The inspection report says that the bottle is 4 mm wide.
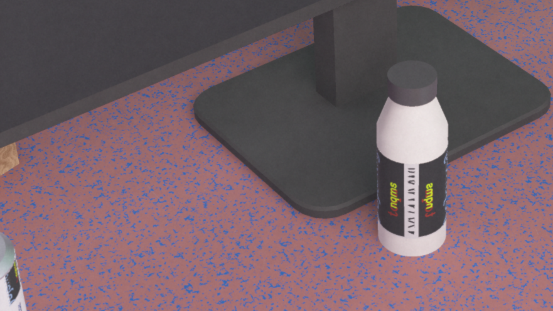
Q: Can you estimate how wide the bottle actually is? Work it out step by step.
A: 4 mm can't be right, so I'll go by the picture.
Depth ~ 94.3 cm
Edges: (376, 158), (447, 158)
Size in the image = 447 - 376 = 71 px
Focal length ~ 1530 px
Physical size = depth * size in the image / focal length = 94.3 * 71 / 1530 = 4.4 cm
